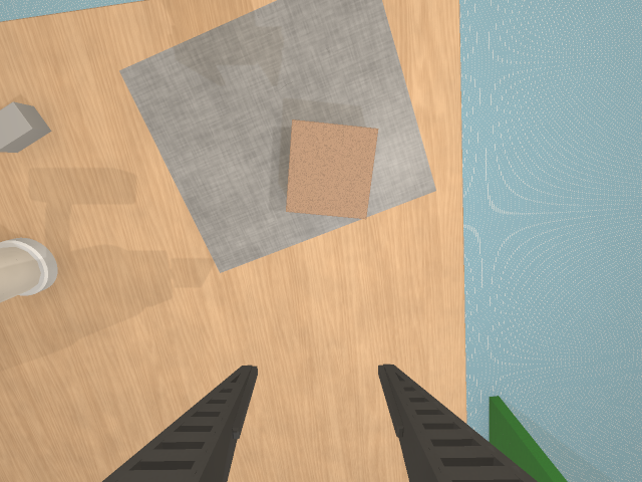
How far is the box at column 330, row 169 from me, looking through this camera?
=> 368mm
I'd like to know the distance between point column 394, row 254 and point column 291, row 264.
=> 168mm
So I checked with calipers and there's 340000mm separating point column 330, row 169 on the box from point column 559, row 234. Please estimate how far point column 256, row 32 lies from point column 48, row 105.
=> 310mm
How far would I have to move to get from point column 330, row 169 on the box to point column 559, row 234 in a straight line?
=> I think there's been a mix-up: it looks like 1448mm, not 340000mm.
